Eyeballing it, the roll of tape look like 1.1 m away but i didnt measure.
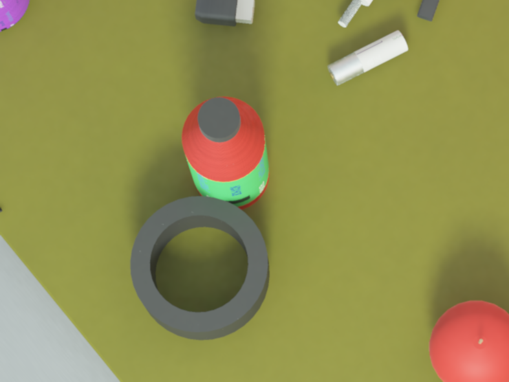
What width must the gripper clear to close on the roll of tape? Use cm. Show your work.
Depth ≈ 134.4 cm
Edges: (144, 305), (258, 229)
Span in pixels = √((258 - 144)² + (305 - 229)²) = 137 px
Focal length ≈ 1740 px
Physical span = depth × span in pixels / focal length = 134.4 × 137 / 1740 = 10.6 cm
